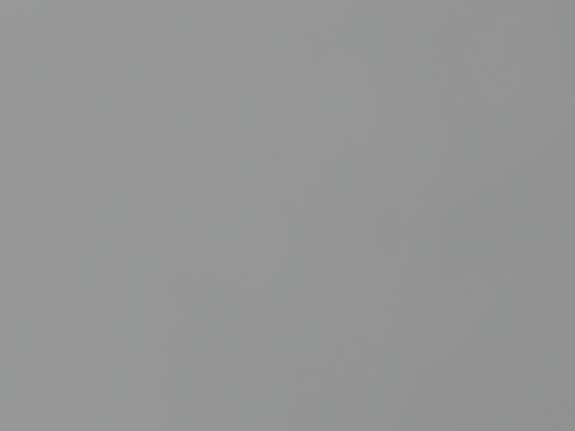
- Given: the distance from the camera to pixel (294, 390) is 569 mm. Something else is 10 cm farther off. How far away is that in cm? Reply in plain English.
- That would be 66.9 cm.
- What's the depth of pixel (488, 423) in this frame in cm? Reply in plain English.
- Pixel (488, 423) is at a depth of 61.4 cm.
